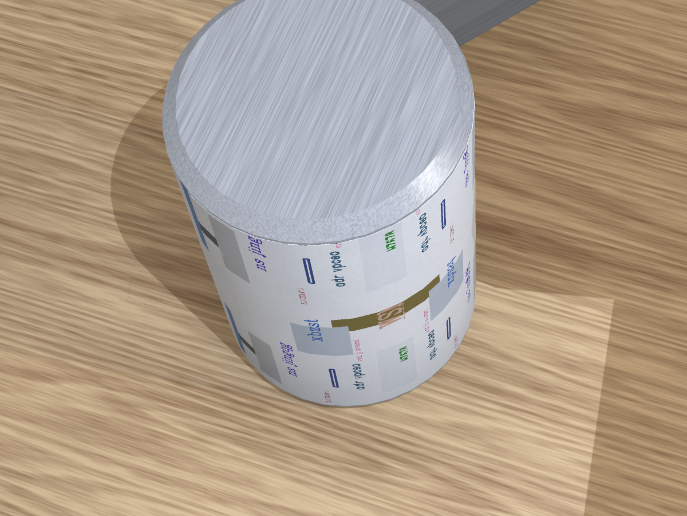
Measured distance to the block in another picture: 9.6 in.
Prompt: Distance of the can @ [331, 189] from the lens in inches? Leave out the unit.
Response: 13.2

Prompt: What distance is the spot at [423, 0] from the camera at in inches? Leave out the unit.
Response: 17.6

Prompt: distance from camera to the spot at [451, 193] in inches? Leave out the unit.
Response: 13.7

